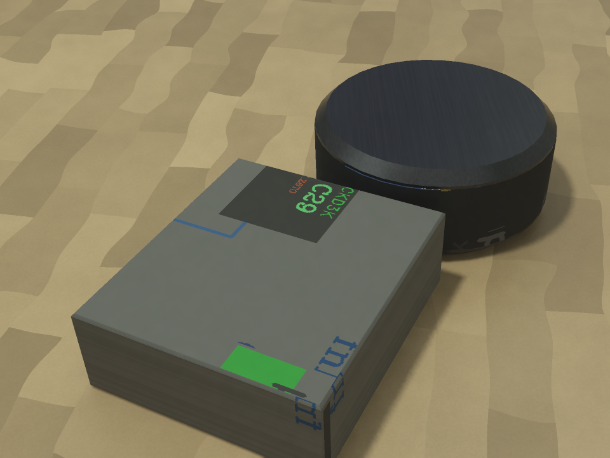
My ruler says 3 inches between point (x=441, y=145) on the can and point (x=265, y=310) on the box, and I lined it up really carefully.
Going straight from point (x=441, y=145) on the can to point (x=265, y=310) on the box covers 3 inches.
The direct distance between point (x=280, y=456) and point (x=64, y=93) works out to 8 inches.
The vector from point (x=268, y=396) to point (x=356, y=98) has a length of 4 inches.
